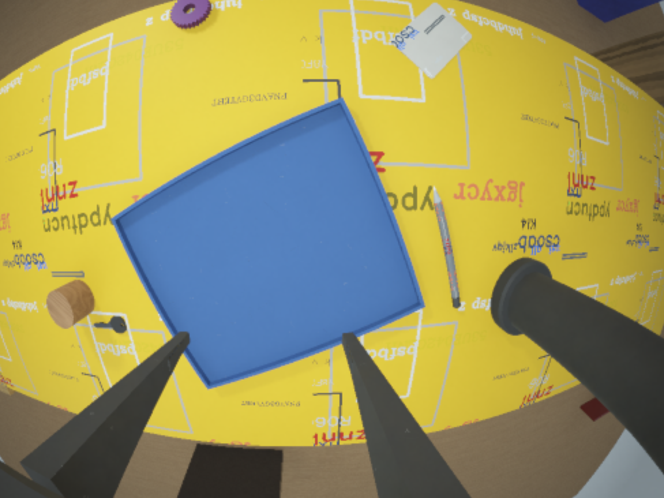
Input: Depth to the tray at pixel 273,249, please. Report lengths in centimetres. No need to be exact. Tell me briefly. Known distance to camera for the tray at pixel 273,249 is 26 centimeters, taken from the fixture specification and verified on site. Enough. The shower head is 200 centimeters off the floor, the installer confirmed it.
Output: The z-distance from the camera to the tray at pixel 273,249 is 26 centimeters.
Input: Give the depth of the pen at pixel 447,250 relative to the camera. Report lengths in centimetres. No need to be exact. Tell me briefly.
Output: In camera coordinates, the pen at pixel 447,250 has a depth of 27 centimeters.
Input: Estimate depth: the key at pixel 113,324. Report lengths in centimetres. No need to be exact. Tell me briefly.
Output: The key at pixel 113,324 has a depth from the camera of 26 centimeters.
